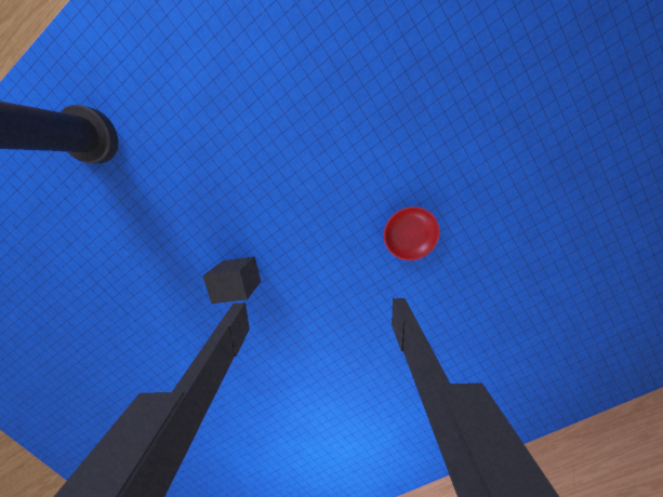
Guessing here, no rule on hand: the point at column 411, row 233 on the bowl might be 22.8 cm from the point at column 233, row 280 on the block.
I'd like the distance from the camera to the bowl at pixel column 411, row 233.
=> 48.1 cm
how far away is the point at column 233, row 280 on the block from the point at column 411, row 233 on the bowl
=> 31.9 cm
